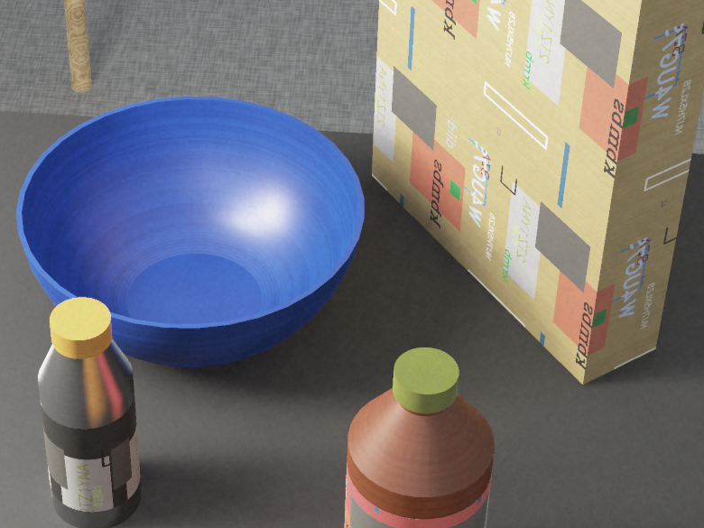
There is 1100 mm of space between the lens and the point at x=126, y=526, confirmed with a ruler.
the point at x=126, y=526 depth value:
1100 mm
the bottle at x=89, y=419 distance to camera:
1037 mm
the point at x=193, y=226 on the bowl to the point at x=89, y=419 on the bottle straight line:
248 mm
